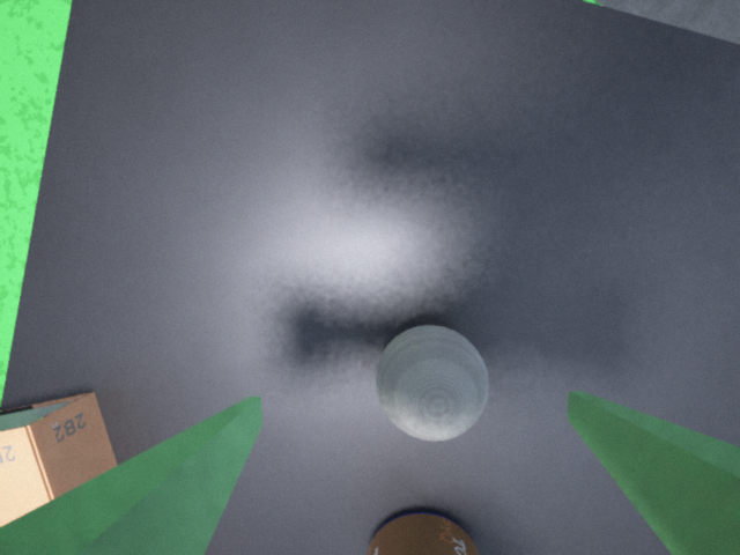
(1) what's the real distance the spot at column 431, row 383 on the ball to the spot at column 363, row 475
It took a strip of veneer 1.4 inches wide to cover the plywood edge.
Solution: 3.2 inches
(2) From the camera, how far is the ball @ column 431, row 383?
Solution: 4.7 inches
